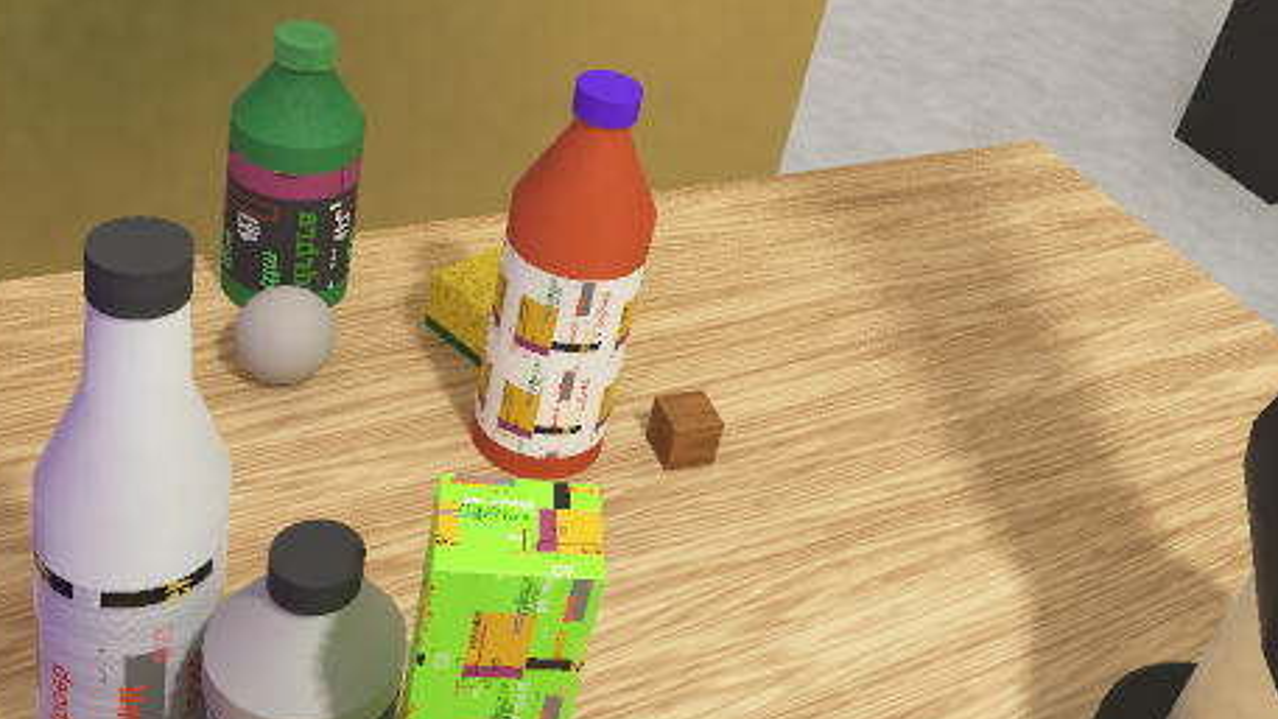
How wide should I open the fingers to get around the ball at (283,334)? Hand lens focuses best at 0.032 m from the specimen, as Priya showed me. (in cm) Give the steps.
Depth: about 70.6 cm
Opposite edges: (233, 334), (334, 334)
Size in pixels = 334 - 233 = 101 px
Focal length: about 1440 px
Actual size = depth * size in pixels / focal length = 70.6 * 101 / 1440 = 5.0 cm
